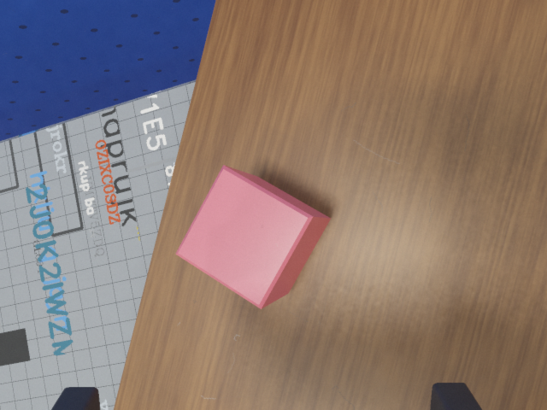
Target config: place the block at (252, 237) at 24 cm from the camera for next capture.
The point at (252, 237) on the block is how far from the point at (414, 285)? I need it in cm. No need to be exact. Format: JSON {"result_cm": 9}
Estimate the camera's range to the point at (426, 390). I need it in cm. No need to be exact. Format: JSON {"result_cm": 24}
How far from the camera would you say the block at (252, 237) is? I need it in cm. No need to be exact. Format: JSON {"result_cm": 21}
